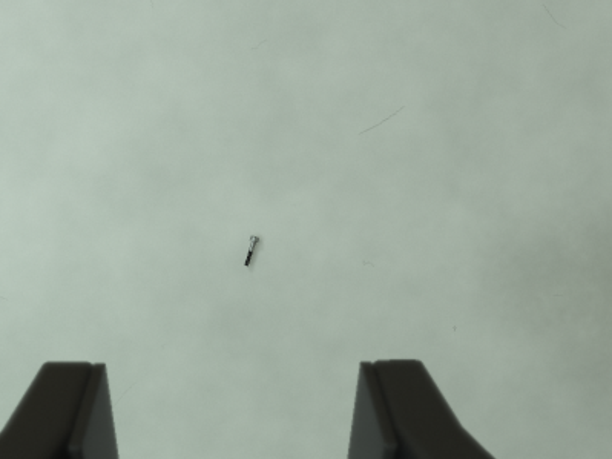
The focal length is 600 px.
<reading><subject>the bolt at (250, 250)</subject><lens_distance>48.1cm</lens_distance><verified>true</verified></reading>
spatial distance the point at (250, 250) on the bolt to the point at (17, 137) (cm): 20.2
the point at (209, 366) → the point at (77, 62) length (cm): 26.1
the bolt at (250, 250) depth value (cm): 48.1
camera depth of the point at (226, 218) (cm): 48.2
